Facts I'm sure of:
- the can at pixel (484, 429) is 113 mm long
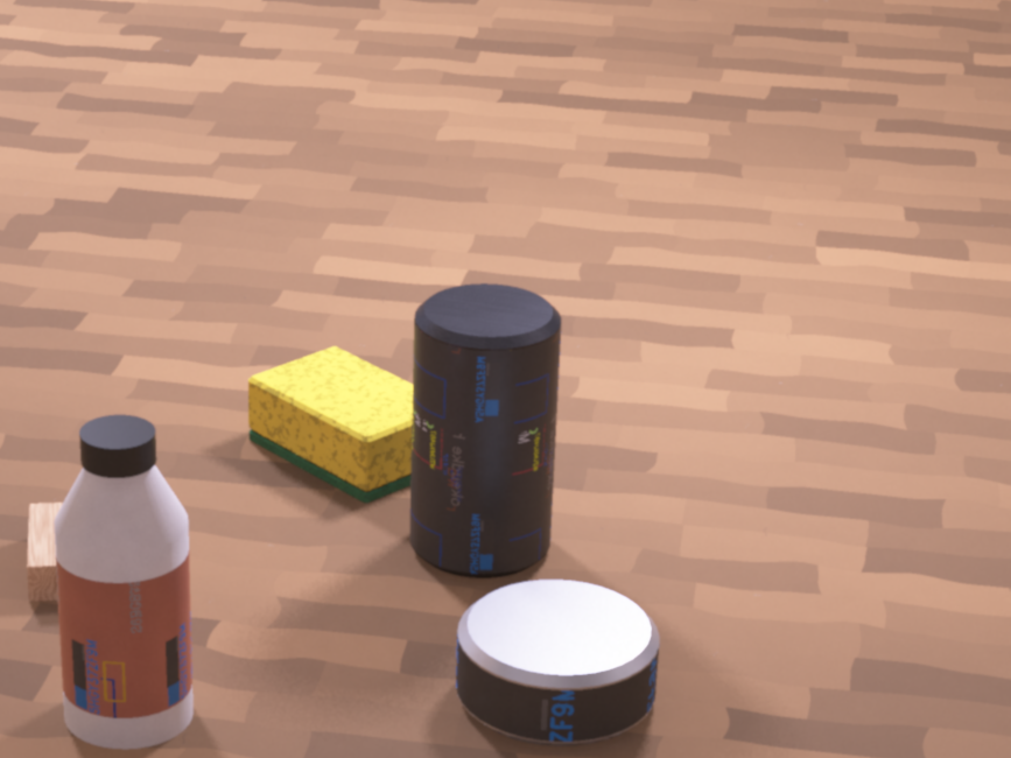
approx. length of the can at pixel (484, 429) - 113 mm.
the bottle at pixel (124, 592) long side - 117 mm.
